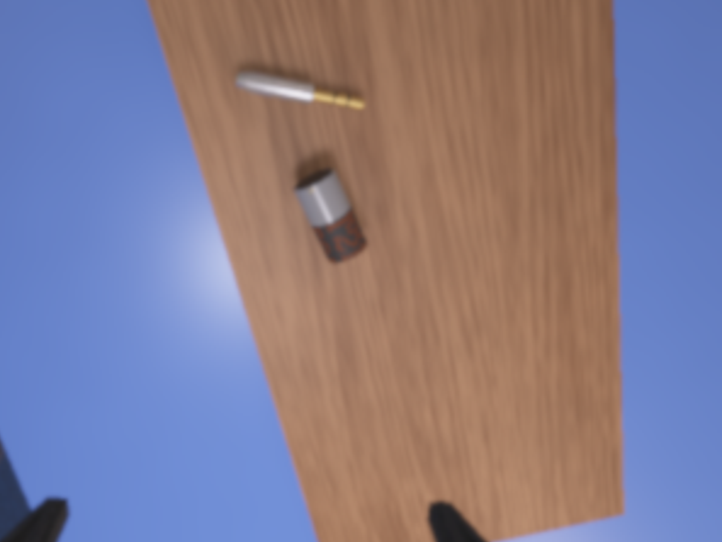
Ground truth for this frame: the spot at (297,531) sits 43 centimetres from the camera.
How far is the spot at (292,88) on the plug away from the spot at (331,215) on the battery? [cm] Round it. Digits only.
6
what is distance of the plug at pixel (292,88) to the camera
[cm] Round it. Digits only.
31
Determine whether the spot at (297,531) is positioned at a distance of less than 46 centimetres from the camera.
Yes.
